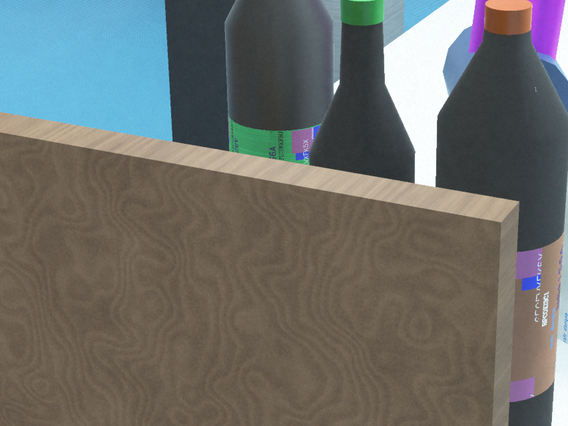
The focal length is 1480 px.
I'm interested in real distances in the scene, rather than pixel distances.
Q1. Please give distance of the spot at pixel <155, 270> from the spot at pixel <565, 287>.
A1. 24.3 in

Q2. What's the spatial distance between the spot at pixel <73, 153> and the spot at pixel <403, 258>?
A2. 5.7 in

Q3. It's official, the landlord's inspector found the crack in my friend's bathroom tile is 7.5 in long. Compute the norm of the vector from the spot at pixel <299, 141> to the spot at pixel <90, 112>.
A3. 98.9 in

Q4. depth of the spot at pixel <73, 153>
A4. 23.6 in

